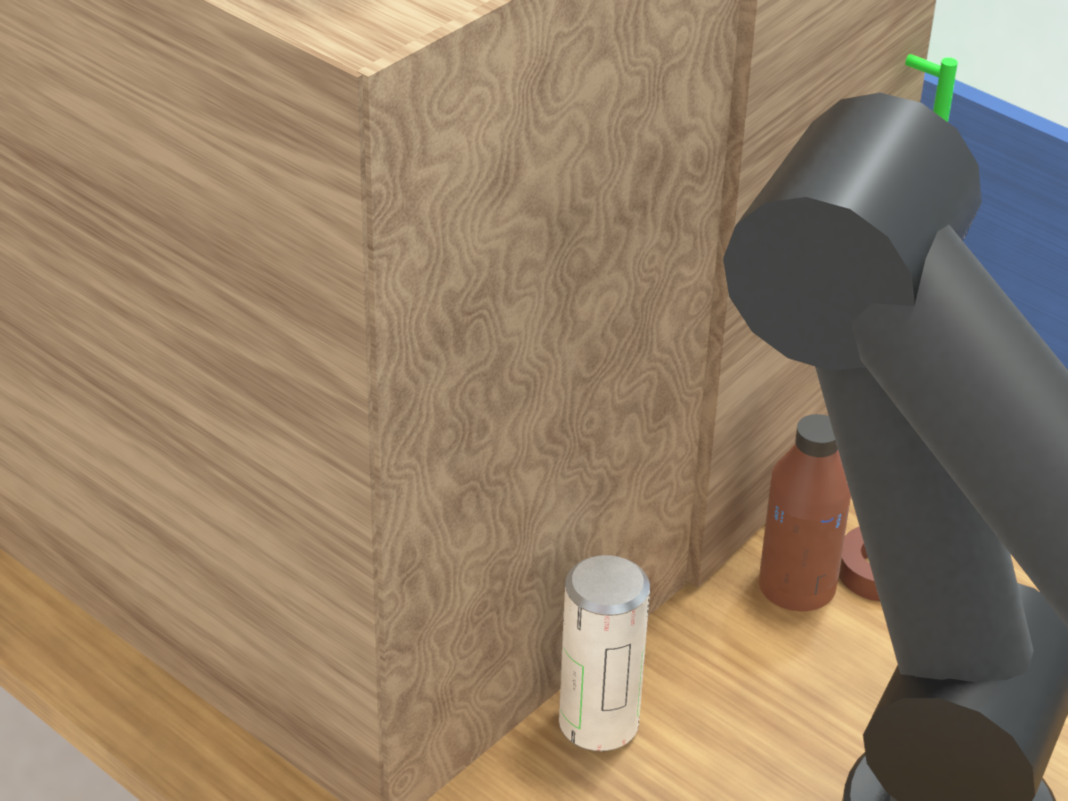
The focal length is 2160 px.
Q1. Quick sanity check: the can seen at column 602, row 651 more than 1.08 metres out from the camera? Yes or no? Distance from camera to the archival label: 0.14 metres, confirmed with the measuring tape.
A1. yes

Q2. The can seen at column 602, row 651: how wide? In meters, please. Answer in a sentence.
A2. I'd put it at 0.05 metres.

